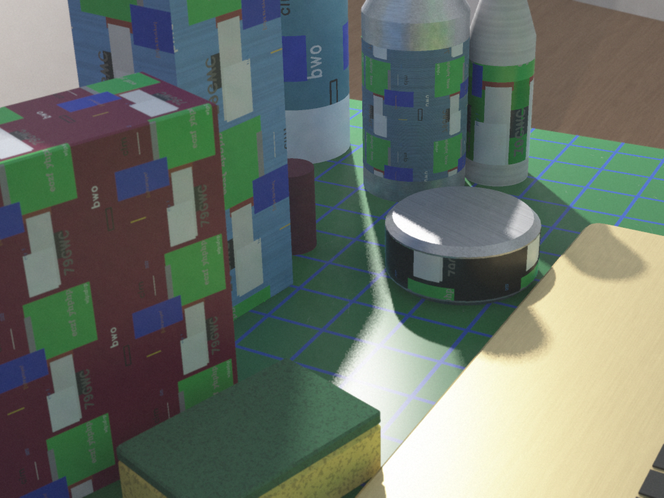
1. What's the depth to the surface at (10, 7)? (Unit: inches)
About 67.9 inches.
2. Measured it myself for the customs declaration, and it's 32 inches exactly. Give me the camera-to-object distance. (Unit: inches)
32 inches.
